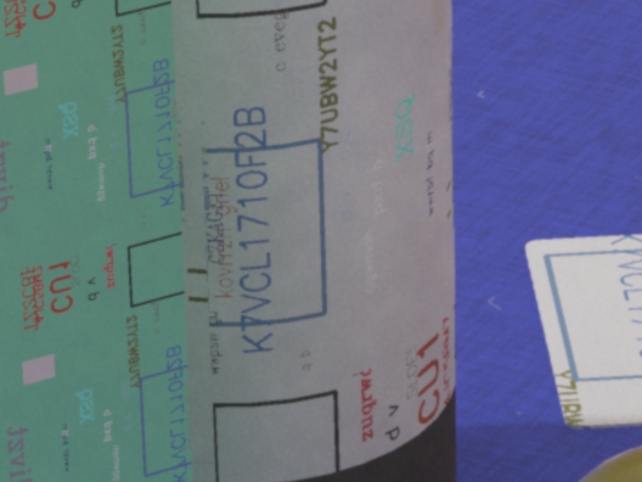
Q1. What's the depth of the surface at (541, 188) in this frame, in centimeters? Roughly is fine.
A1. 109

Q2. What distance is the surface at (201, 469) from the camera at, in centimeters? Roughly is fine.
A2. 89

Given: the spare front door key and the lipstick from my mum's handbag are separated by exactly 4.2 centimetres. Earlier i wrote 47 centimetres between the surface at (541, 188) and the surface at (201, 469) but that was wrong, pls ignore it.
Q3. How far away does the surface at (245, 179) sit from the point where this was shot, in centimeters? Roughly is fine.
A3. 86

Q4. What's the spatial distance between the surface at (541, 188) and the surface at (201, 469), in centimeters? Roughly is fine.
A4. 22

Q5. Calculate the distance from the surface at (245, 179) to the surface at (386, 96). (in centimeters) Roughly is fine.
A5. 3

